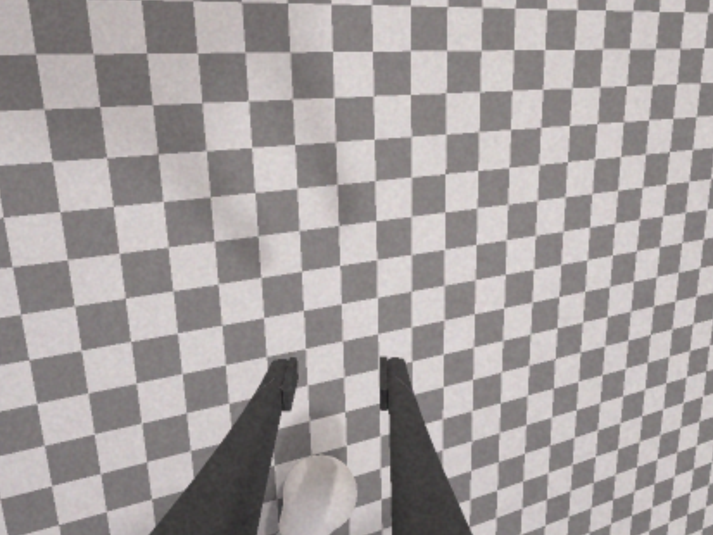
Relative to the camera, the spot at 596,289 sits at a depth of 21.8 cm.
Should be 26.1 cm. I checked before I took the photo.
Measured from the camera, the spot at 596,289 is 26.1 cm away.
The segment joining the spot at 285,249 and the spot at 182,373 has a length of 4.7 cm.
